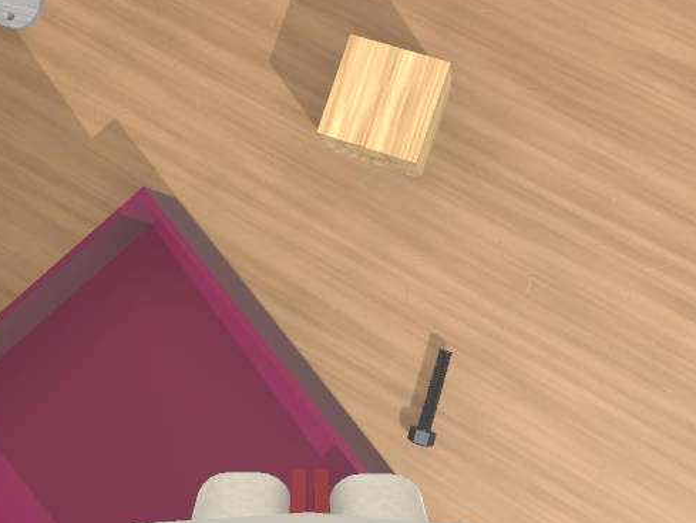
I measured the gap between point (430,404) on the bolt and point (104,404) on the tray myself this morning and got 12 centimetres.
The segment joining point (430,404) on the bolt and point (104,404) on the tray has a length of 12 centimetres.
